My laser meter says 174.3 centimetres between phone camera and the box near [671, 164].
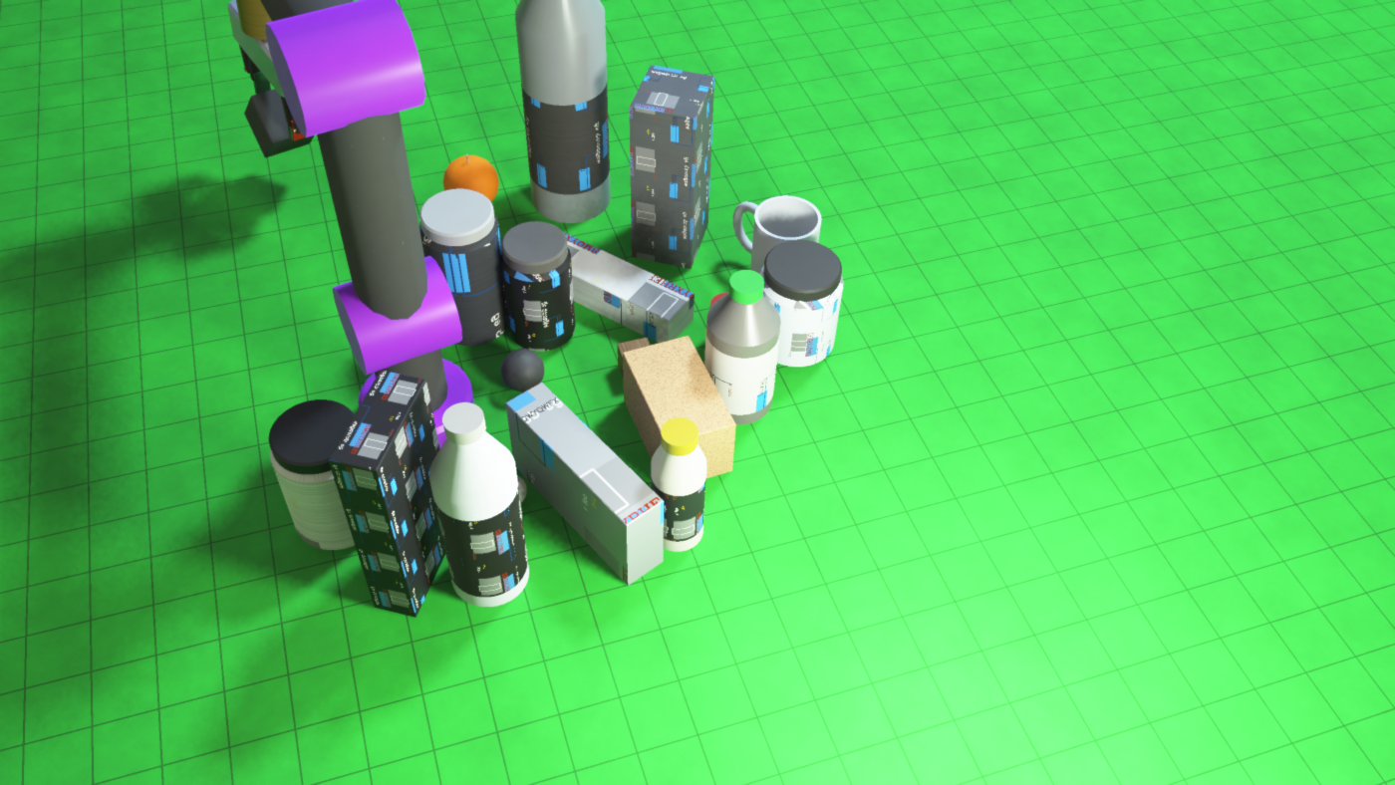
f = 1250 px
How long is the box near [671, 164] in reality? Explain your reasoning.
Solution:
Depth ≈ 174.3 cm (from the question)
Edge pixels: (664, 263), (673, 69)
Apparent size = √((673 - 664)² + (263 - 69)²) = 194 px
Physical size = depth · apparent size / focal length = 174.3 · 194 / 1250 = 27.1 cm
